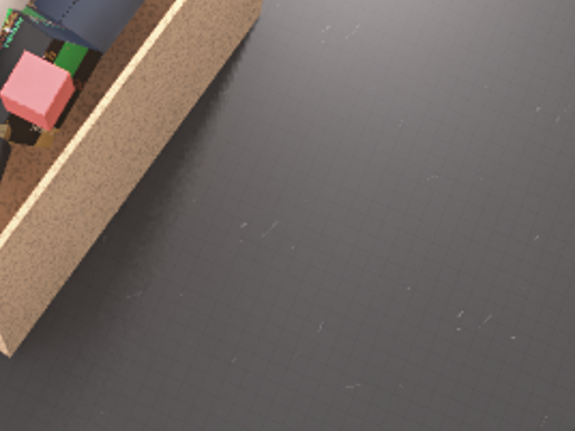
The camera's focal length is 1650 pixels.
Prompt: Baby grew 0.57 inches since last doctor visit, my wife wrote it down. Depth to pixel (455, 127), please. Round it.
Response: roughly 45 inches

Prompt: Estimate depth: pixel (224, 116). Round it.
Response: roughly 45 inches

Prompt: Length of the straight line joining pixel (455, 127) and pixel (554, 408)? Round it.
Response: roughly 8 inches

